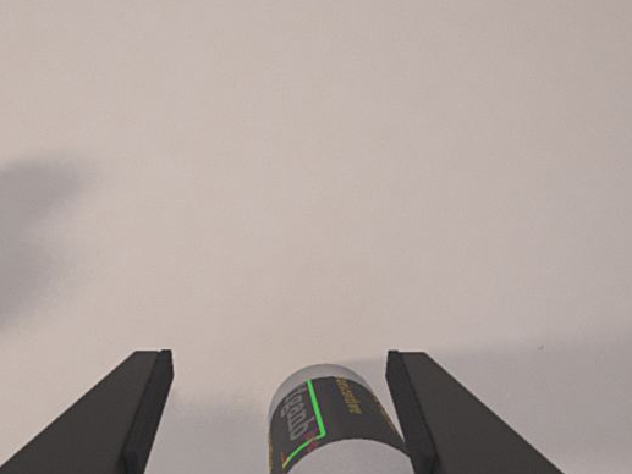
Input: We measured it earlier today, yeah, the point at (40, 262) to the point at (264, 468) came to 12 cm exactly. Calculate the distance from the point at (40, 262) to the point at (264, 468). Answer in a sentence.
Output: You said it's 12 cm.
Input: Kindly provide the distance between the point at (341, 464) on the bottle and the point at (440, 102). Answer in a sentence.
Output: It comes to 13.9 cm.
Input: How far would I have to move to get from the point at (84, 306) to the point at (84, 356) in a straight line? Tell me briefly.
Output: 2 cm
